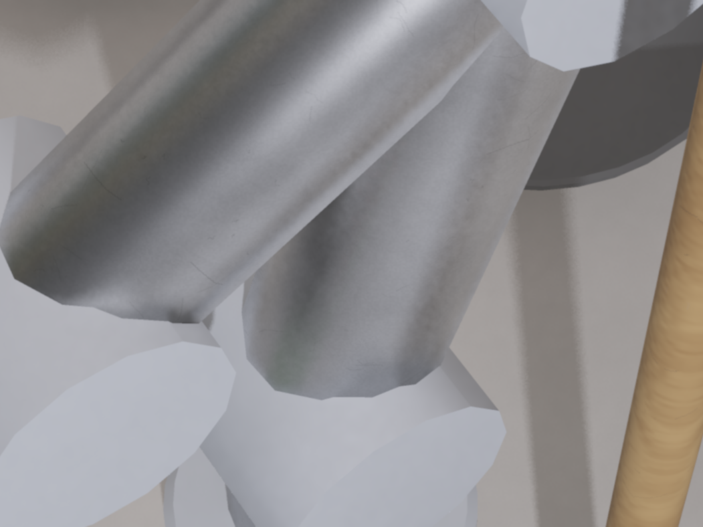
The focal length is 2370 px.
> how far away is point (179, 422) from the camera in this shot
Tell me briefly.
Point (179, 422) is at a depth of 733 mm.
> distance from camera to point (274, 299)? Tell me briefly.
Point (274, 299) is at a depth of 755 mm.
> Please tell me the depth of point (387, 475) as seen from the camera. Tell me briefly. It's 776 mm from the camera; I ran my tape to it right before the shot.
Along the camera's viewing axis, point (387, 475) is 776 mm out.
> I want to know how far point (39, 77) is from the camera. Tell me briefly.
The distance between the lens and point (39, 77) is 1032 mm.
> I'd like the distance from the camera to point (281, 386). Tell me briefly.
Measured from the camera, point (281, 386) is 770 mm away.
